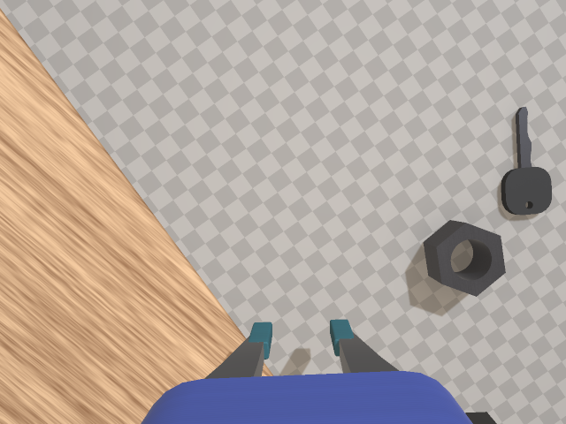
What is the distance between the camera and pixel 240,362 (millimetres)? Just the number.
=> 114
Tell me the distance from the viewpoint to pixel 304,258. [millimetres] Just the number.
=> 176
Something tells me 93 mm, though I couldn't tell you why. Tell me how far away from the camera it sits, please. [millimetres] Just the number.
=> 176
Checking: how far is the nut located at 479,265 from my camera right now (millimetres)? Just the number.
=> 164
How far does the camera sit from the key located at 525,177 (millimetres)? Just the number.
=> 165
